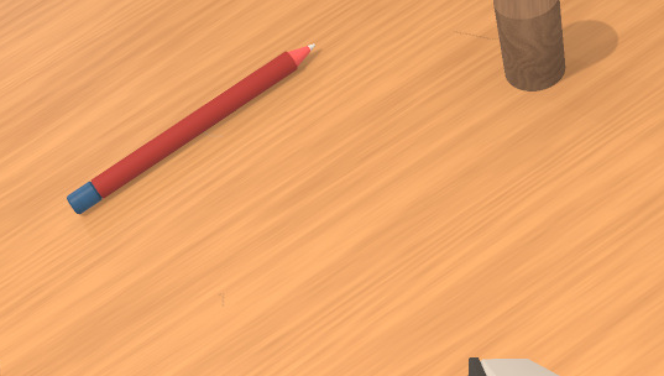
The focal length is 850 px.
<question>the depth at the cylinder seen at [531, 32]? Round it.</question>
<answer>roughly 33 cm</answer>
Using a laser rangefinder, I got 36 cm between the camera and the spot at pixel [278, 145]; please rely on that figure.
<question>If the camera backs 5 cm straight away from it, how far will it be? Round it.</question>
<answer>41 cm</answer>
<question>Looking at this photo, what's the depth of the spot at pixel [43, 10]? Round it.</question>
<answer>roughly 47 cm</answer>
